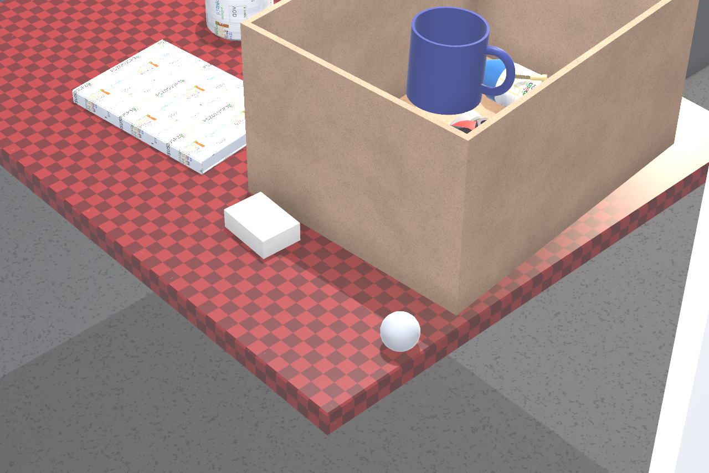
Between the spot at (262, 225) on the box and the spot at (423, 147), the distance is 0.24 m.
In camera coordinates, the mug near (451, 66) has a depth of 1.6 m.
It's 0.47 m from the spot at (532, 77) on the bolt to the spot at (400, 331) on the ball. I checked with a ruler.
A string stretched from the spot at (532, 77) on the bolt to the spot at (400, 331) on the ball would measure 0.47 m.
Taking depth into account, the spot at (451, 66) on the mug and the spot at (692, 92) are 1.76 m apart.
